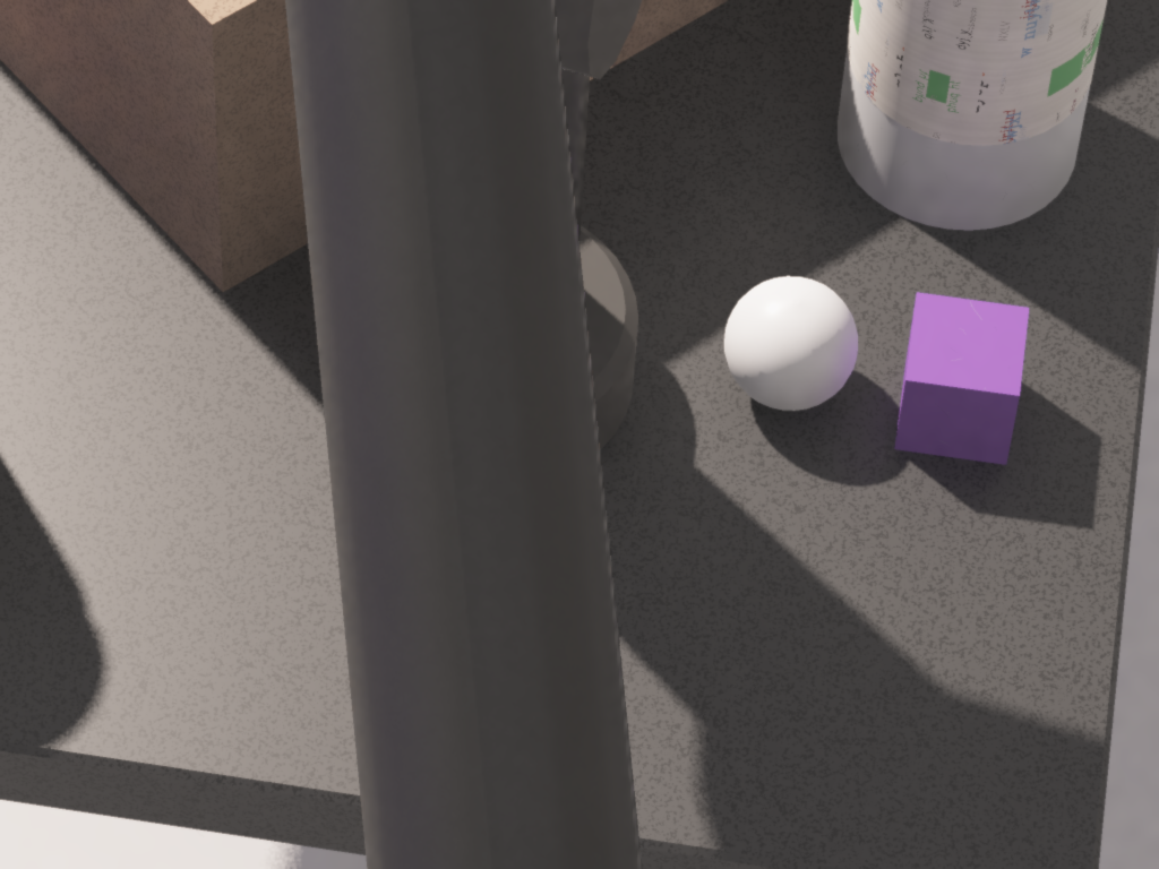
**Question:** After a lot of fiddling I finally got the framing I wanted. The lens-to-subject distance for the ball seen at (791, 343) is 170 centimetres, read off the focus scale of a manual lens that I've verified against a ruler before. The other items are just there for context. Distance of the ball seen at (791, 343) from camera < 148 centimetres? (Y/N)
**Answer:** N.

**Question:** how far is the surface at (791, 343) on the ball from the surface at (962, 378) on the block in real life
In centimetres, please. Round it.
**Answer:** 7 centimetres.

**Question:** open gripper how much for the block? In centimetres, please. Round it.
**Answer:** 4 centimetres.

